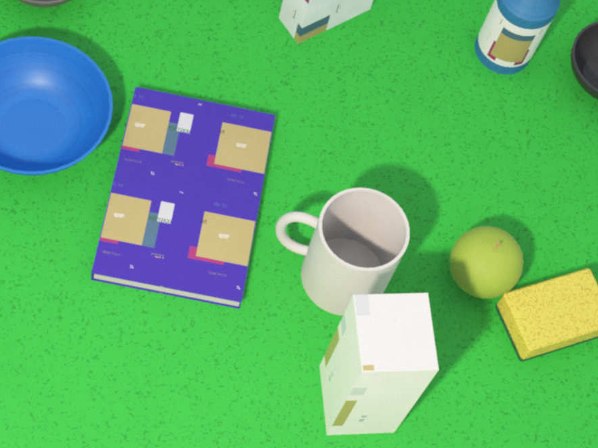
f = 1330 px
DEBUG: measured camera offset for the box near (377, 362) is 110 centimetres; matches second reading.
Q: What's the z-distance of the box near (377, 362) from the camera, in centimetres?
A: According to the information above, 110 cm.
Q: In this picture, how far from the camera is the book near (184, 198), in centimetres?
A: 131.9 cm.
